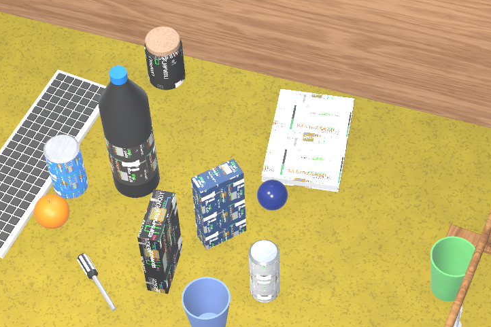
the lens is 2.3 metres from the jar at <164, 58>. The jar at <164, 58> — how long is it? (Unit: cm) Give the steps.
Distance ≈ 230.0 cm, as given
Edges: (160, 26), (168, 89)
Size in pixels = √((168 − 160)² + (89 − 26)²) = 64 px
Focal length ≈ 1150 px
True size = distance × size in pixels / focal length = 230.0 × 64 / 1150 = 12.8 cm
